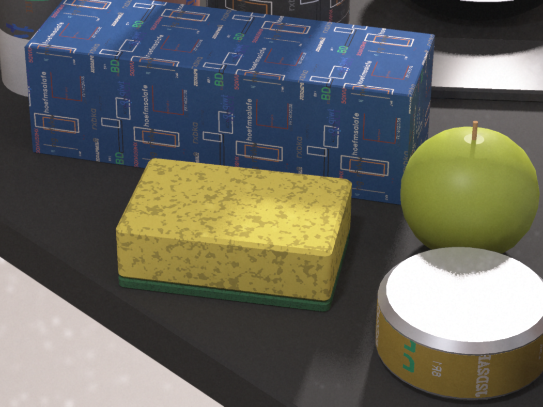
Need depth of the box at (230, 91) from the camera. 92.3 cm
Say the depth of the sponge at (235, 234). 84.4 cm
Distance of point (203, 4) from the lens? 114.3 cm
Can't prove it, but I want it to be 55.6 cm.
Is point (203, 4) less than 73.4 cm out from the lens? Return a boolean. False
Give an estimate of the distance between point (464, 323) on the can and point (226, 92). 21.4 cm
